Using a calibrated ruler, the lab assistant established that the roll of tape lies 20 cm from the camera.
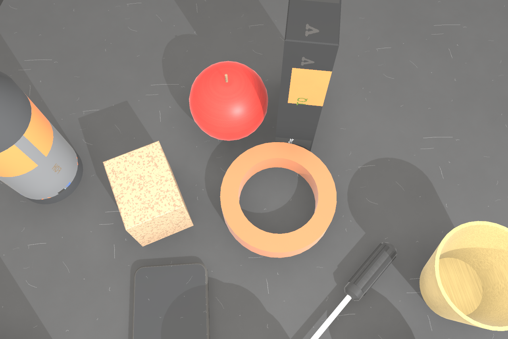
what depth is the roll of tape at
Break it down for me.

Depth = 20.0 cm (your figure)
Answer: 20.0 cm
